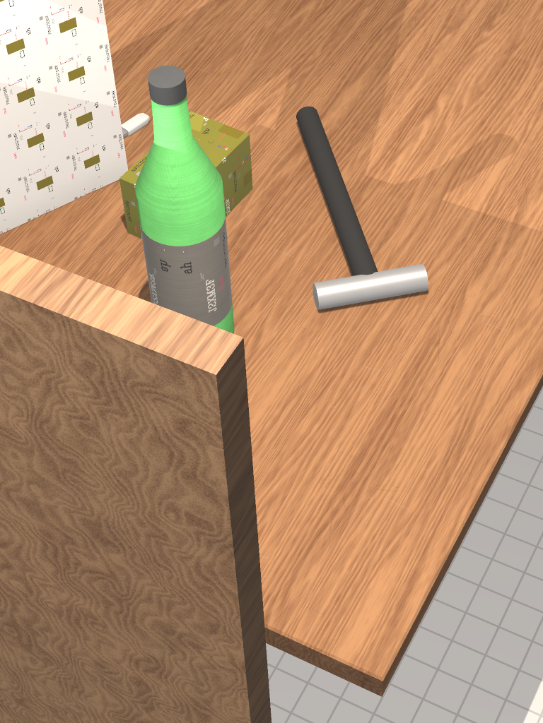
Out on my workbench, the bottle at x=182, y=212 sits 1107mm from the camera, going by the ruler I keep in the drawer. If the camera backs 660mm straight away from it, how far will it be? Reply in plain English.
Going by the figure you gave, it's 1767mm.
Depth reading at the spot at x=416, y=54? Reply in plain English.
The depth is 1555mm.
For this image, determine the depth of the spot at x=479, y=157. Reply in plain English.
1429mm from the camera.
